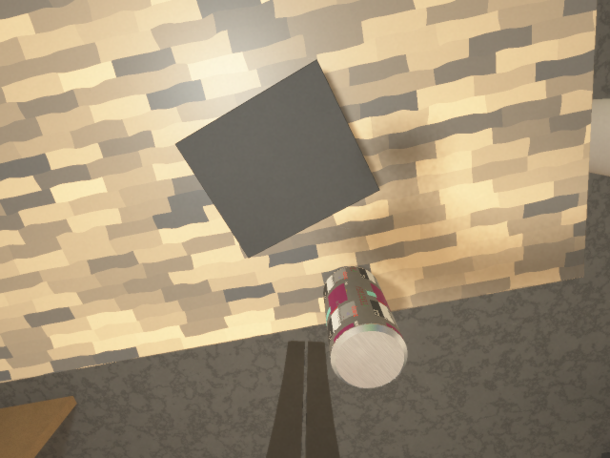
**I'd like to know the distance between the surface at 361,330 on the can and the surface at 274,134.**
0.181 m.

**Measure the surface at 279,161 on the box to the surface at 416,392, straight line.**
1.426 m.

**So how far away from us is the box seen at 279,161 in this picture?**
0.304 m.

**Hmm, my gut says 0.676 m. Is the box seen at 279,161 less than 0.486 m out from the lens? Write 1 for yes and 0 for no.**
1

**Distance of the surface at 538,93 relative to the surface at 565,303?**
1.287 m.

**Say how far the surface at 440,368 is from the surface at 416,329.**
0.219 m.

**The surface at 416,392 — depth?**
1.428 m.

